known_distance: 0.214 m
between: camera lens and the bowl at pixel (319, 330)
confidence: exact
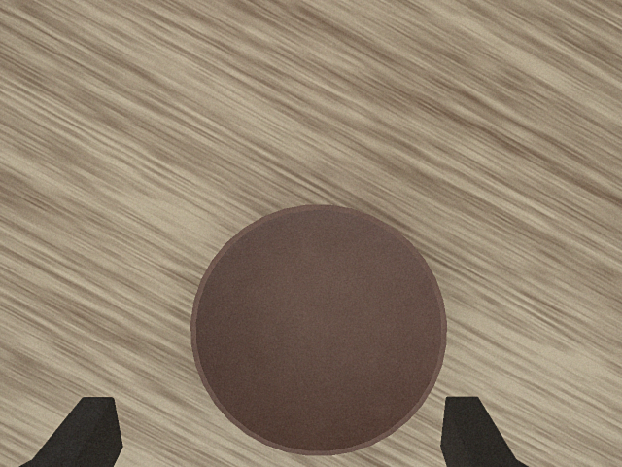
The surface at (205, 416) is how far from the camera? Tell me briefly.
The distance between the lens and the surface at (205, 416) is 0.221 m.
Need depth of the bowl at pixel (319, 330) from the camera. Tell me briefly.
The depth of the bowl at pixel (319, 330) is 0.214 m.
